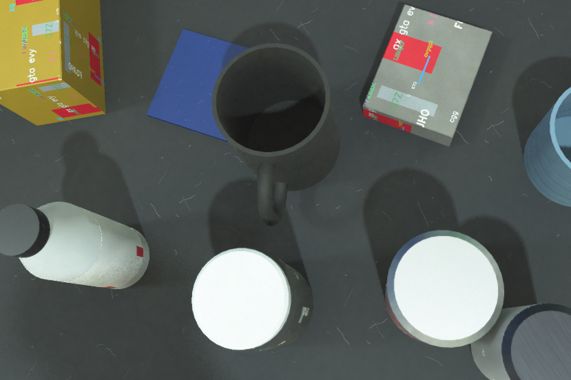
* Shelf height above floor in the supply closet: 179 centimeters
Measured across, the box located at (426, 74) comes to 7 centimeters.
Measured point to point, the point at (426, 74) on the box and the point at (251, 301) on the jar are 23 centimeters apart.
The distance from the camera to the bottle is 41 centimeters.
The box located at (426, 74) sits 51 centimeters from the camera.
